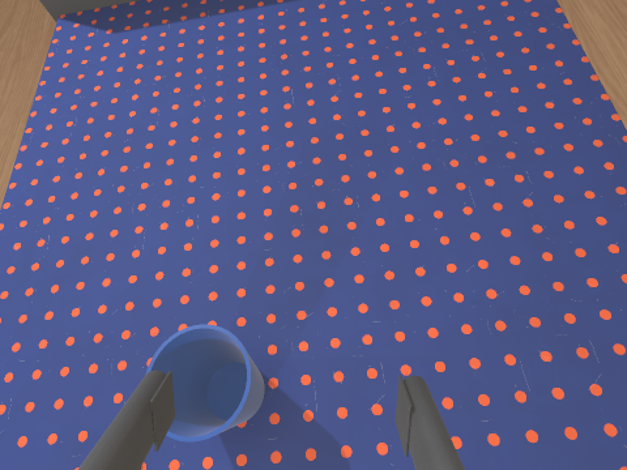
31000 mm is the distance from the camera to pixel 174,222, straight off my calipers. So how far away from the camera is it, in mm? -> That 31000 mm doesn't fit this picture. I'd estimate 452 mm.
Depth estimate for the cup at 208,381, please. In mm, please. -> 365 mm
